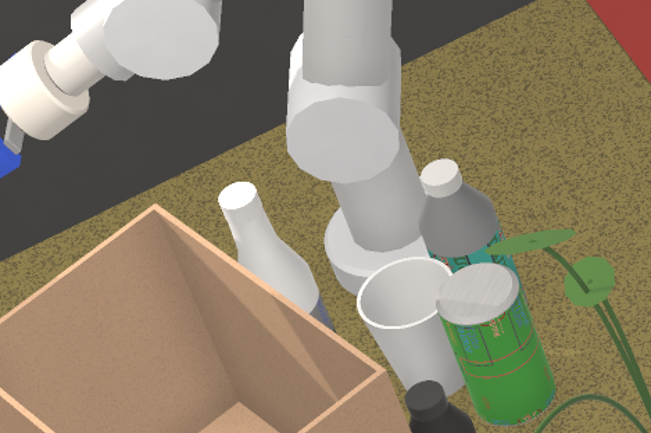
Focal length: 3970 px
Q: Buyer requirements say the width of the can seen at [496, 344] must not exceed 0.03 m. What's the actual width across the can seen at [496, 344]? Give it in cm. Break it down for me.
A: Distance ≈ 303.7 cm
Edges: (457, 359), (535, 330)
Size in pixels = √((535 - 457)² + (359 - 330)²) = 83 px
True size = distance · size in pixels / focal length = 303.7 · 83 / 3970 = 6.3 cm
